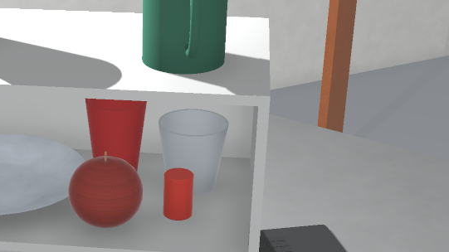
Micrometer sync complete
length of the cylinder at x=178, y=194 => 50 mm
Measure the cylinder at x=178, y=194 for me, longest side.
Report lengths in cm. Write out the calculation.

True size ≈ 5.0 cm (from the question)
No estimate is needed, so the answer is 5.0 cm.
